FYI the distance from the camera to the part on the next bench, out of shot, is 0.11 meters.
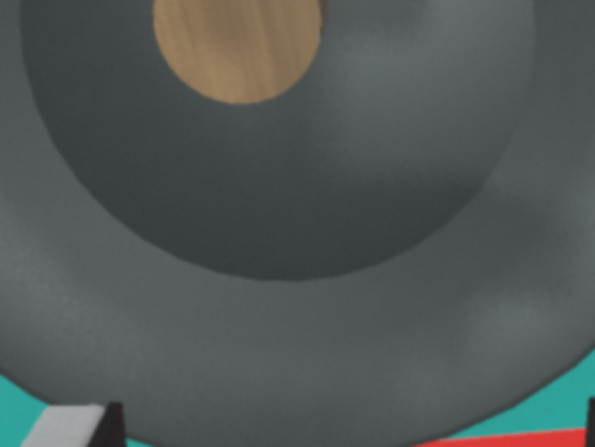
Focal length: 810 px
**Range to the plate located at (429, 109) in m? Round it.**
I'd estimate 0.23 meters.

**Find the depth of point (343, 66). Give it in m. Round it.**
Close to 0.23 meters.

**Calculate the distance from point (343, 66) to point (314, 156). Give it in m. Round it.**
Roughly 0.03 meters.

